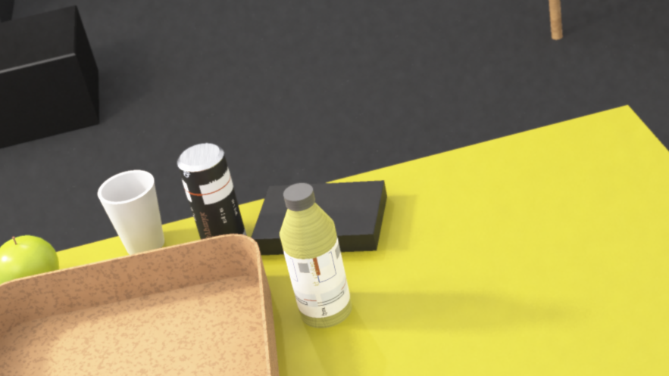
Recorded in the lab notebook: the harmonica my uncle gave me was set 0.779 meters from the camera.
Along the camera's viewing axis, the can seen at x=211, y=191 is 1.222 meters out.
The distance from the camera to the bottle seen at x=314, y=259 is 1.102 meters.
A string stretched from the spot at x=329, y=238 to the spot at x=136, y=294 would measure 0.271 meters.
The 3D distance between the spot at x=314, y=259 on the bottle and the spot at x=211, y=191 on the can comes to 0.182 meters.
